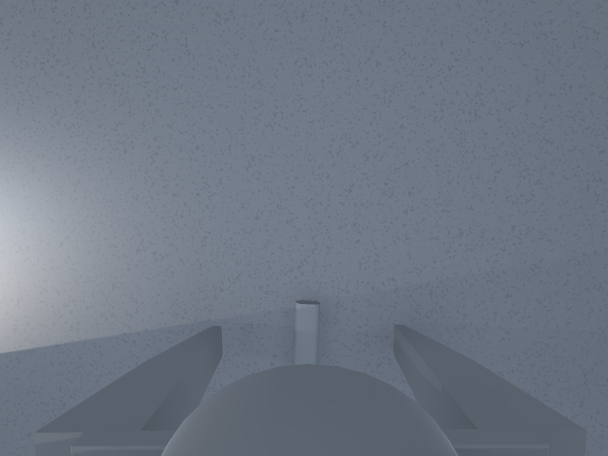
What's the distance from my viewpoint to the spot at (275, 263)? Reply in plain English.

Seen from the camera, the spot at (275, 263) lies at a depth of 161 millimeters.

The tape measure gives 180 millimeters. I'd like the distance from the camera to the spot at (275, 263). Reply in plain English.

The depth of the spot at (275, 263) is 180 millimeters.

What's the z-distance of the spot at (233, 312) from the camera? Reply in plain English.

The z-distance from the camera to the spot at (233, 312) is 182 millimeters.

